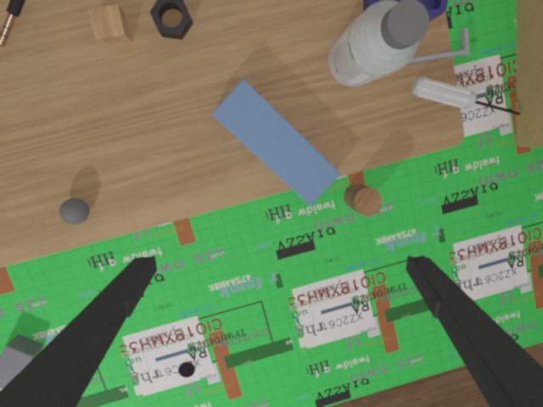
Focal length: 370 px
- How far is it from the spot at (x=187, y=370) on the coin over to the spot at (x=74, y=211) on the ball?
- 209 millimeters
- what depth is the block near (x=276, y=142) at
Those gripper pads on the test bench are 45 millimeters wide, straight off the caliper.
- 355 millimeters
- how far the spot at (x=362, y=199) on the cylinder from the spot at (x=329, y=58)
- 143 millimeters
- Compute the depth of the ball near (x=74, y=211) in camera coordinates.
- 345 millimeters
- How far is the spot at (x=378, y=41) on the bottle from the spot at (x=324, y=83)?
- 103 millimeters
